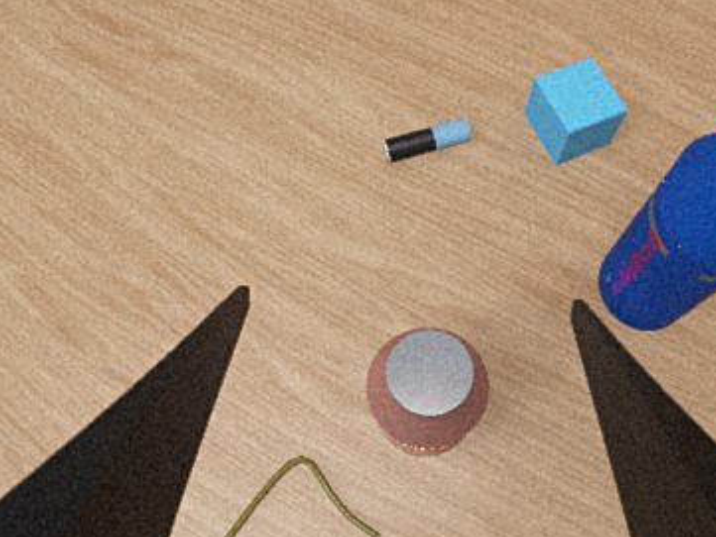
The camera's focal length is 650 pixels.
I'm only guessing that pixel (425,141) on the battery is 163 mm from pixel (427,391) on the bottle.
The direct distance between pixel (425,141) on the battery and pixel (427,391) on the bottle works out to 180 mm.
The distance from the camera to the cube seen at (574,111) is 328 mm.
